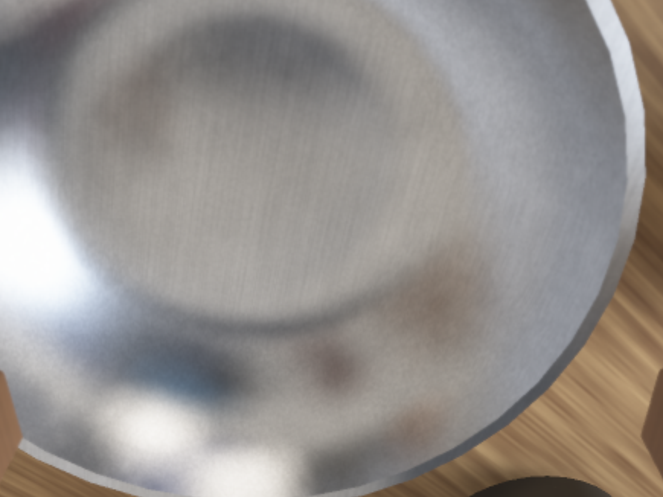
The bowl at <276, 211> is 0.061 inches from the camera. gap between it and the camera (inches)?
About 6.3 inches, going by the photo. Is 0.061 inches a typo?
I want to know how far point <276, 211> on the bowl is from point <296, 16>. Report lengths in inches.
1.6 inches
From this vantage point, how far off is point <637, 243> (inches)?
6.8 inches
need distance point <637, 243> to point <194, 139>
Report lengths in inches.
4.1 inches
